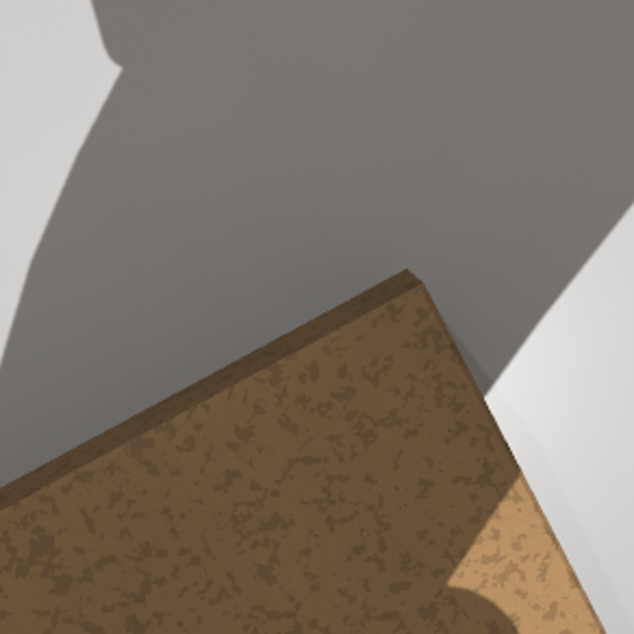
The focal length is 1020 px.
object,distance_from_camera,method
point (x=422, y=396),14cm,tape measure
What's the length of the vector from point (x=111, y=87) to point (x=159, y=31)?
It comes to 1.1cm.

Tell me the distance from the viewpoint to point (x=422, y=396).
I'll go with the given 14cm.

